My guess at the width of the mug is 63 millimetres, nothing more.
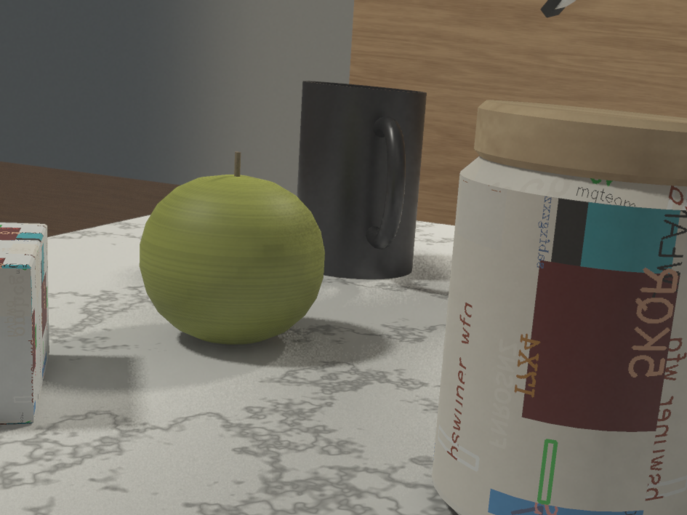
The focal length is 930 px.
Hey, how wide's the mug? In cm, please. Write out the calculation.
Distance from the camera ≈ 55.0 cm
Edges: (298, 177), (418, 186)
Apparent span = √((418 - 298)² + (186 - 177)²) = 120 px
True span = distance from the camera · apparent span / focal length = 55.0 · 120 / 930 = 7.1 cm
